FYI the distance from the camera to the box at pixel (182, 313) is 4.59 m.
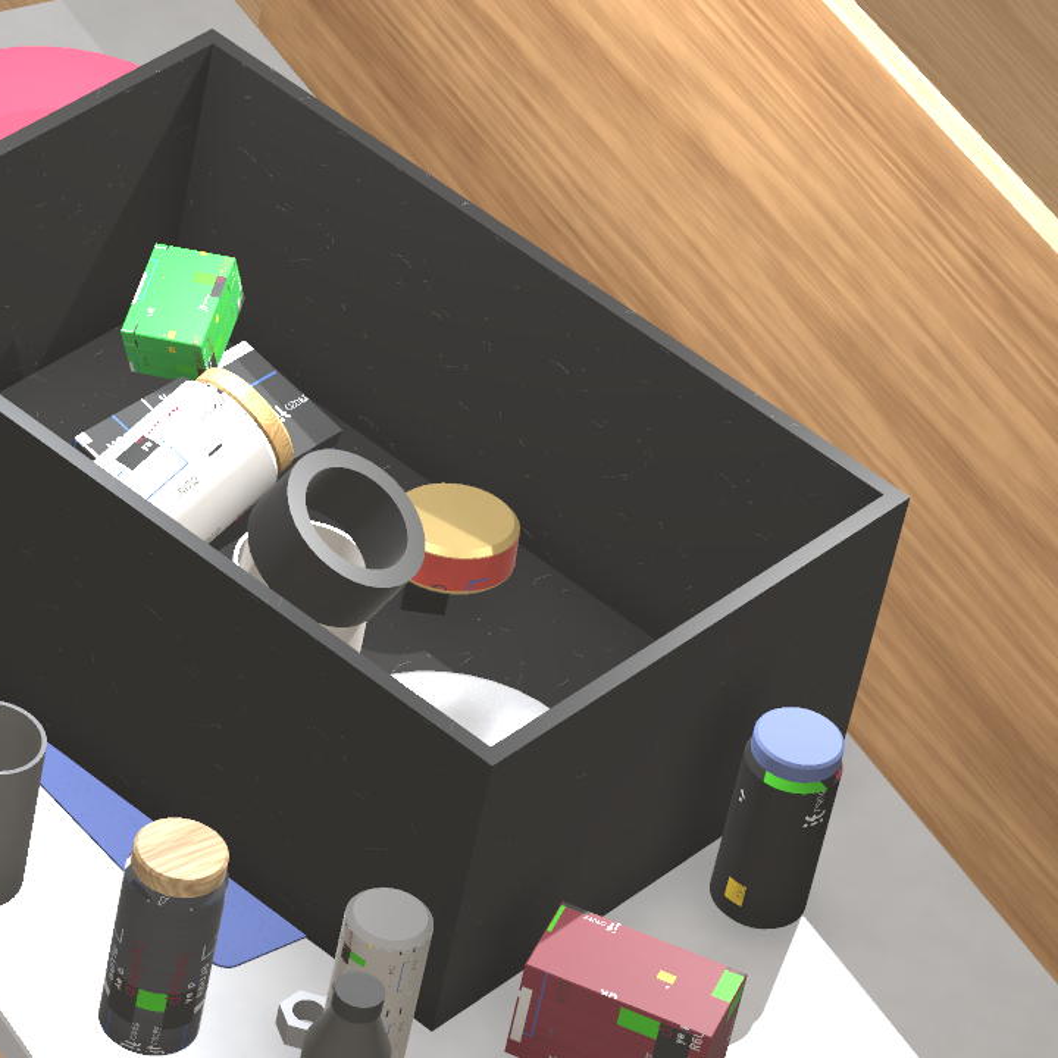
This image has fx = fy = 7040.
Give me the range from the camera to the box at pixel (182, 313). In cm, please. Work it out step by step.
Depth = 459.0 cm (as stated)
So the depth is 459.0 cm.
